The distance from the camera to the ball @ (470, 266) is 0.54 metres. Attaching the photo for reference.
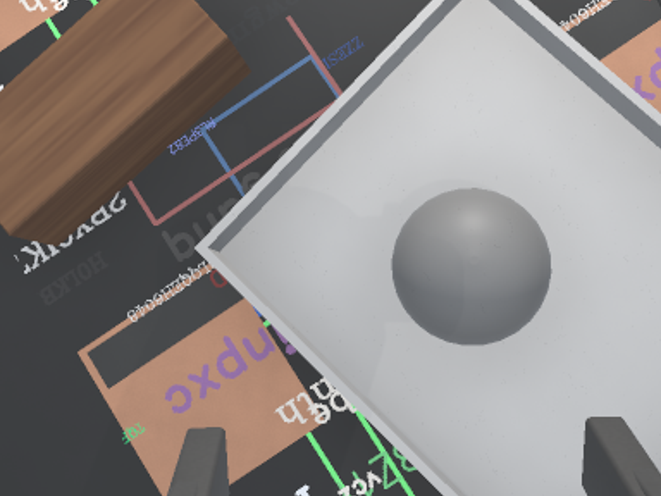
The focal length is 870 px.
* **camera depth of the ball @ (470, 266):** 0.54 metres
